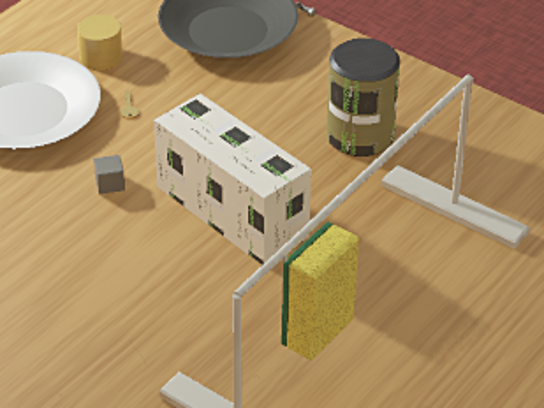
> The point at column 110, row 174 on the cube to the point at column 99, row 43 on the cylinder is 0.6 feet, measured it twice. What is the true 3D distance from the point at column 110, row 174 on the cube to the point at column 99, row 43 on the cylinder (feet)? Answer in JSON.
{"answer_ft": 0.6}
